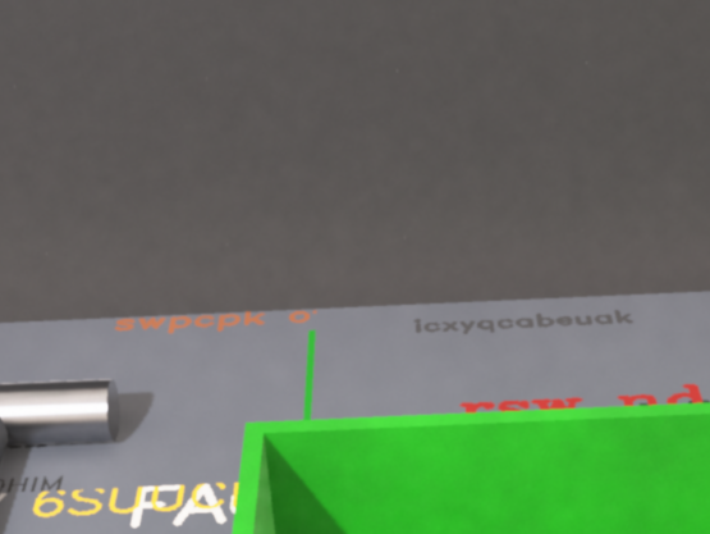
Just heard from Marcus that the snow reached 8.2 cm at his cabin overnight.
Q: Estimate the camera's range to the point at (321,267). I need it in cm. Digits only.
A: 83.7
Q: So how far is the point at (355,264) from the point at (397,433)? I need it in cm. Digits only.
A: 29.9
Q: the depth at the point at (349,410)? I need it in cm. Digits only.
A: 68.2
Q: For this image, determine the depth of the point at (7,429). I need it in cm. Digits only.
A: 66
